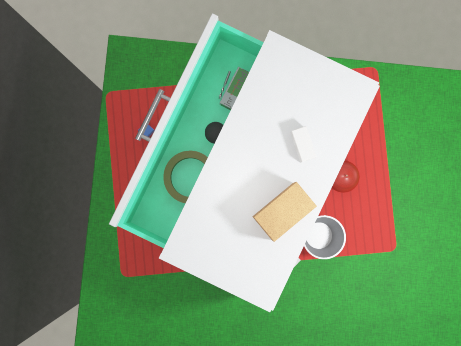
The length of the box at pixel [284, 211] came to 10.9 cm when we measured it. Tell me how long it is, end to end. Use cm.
10.9 cm.

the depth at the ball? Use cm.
Around 144.9 cm.

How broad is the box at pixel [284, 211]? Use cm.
Around 6.5 cm.

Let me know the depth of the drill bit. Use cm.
Around 149.9 cm.

